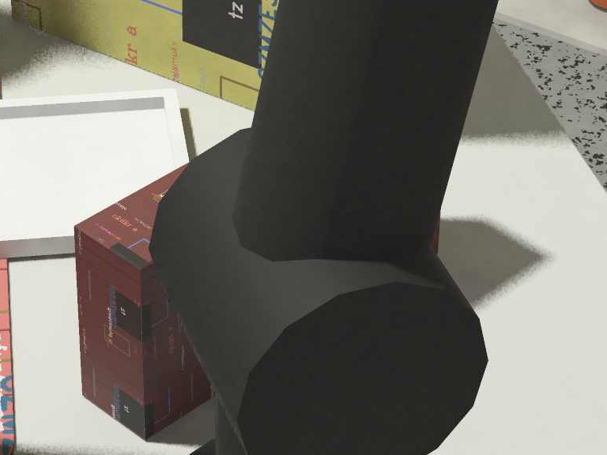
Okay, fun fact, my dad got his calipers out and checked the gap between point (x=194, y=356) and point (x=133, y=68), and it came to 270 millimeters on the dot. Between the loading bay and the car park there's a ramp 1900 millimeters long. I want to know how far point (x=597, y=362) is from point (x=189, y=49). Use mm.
around 286 millimeters
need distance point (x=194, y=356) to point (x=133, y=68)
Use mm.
270 millimeters
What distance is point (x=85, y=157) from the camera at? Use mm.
around 1155 millimeters
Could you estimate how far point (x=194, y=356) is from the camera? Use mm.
around 999 millimeters
